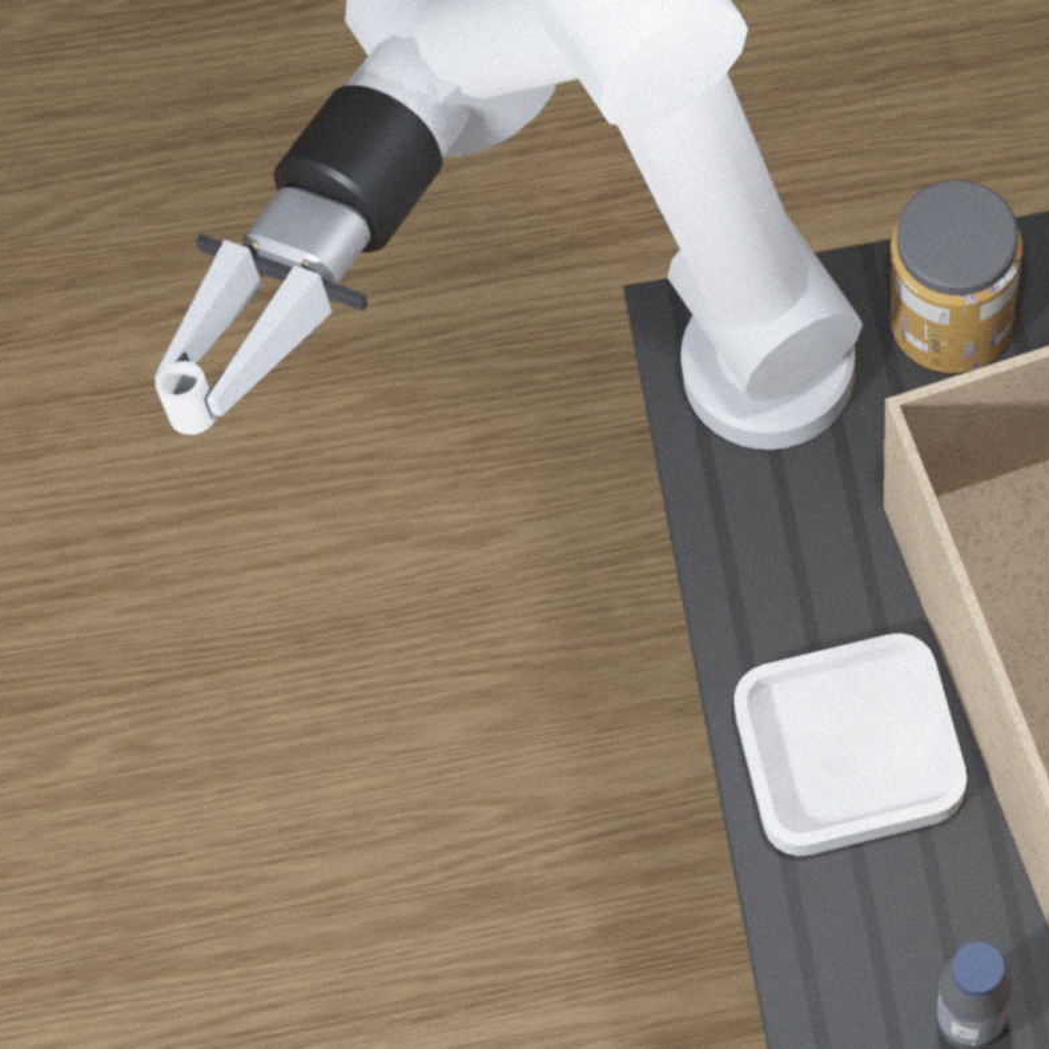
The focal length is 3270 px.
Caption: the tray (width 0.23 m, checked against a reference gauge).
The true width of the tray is 0.23 m.
